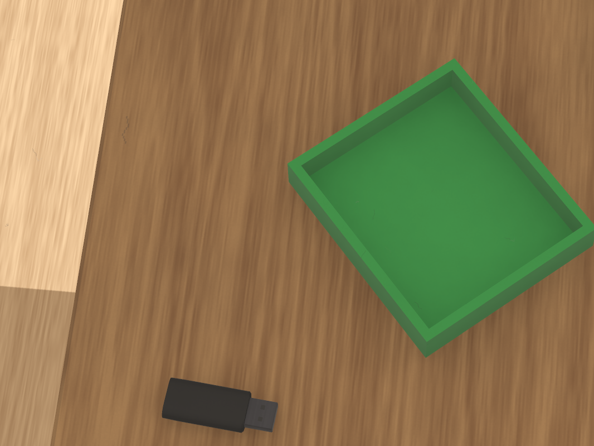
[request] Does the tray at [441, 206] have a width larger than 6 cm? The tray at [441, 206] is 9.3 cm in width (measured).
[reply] Yes
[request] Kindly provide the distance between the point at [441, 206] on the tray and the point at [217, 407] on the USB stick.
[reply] 13.5 cm
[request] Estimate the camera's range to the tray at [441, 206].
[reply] 93.4 cm
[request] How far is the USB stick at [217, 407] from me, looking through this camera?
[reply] 88.8 cm
